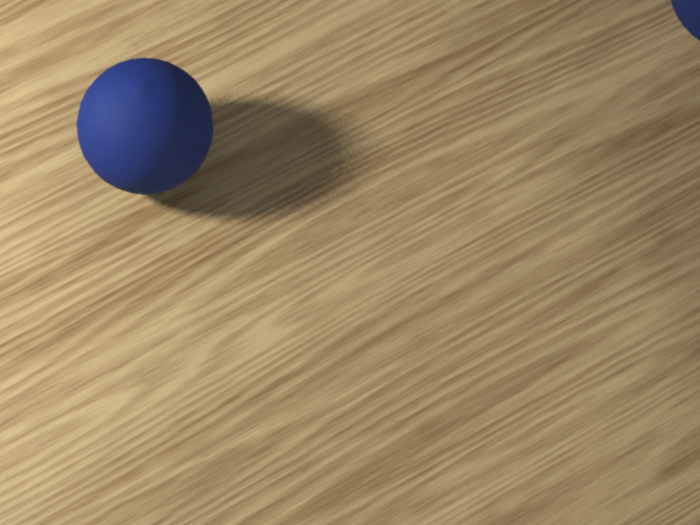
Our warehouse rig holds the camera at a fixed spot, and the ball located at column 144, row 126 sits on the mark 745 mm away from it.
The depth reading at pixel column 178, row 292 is 764 mm.
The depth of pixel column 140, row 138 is 745 mm.
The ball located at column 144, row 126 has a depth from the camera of 745 mm.
